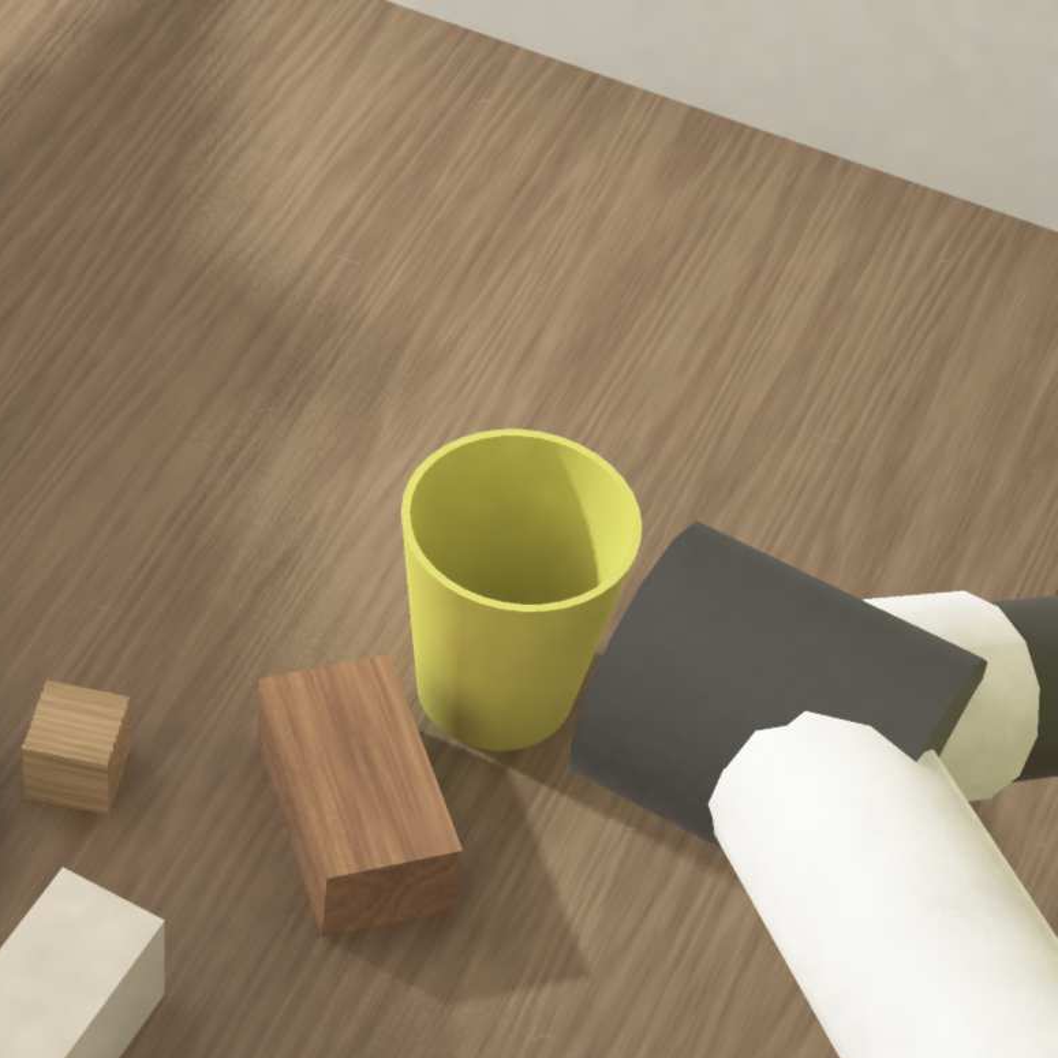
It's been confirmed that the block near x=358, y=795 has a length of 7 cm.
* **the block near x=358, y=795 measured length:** 7 cm
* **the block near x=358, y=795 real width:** 4.1 cm
